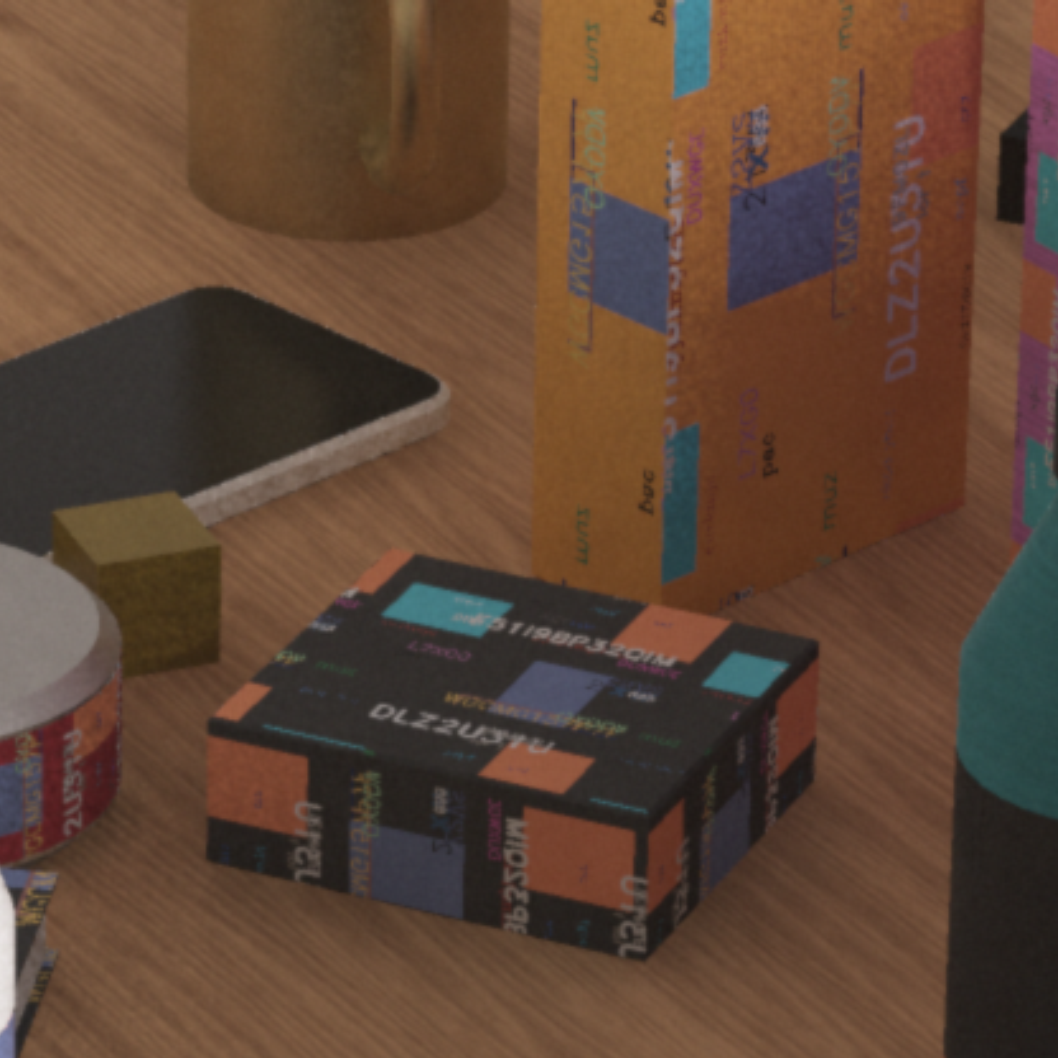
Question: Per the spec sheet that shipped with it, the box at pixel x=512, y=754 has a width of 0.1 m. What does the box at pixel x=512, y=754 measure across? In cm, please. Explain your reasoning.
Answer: True span ≈ 10.0 cm (given)
There's nothing to calculate: the width is 10.0 cm.
